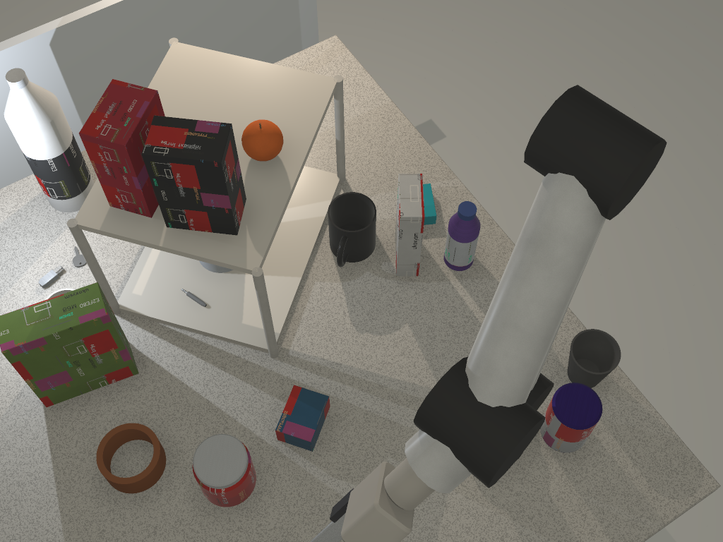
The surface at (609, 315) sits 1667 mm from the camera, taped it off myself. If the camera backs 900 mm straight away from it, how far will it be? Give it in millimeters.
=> 2567 mm
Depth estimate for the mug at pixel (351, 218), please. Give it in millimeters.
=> 1205 mm
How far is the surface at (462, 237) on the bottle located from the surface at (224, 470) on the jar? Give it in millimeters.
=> 403 mm
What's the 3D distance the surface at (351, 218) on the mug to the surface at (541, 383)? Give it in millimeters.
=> 401 mm
